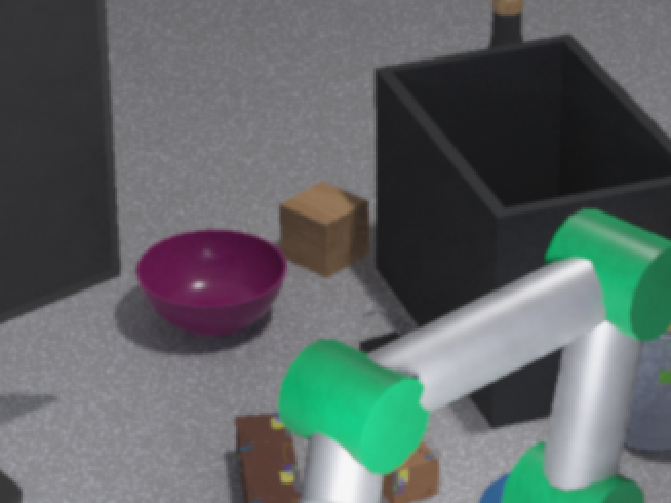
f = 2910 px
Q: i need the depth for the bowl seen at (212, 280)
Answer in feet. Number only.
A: 9.3
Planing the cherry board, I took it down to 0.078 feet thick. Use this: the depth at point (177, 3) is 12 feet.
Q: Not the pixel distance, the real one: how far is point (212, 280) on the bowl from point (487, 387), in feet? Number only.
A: 1.2
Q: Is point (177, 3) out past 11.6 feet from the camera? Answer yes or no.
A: Yes
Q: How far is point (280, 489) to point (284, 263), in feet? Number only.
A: 1.2
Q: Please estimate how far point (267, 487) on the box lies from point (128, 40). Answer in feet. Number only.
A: 3.4
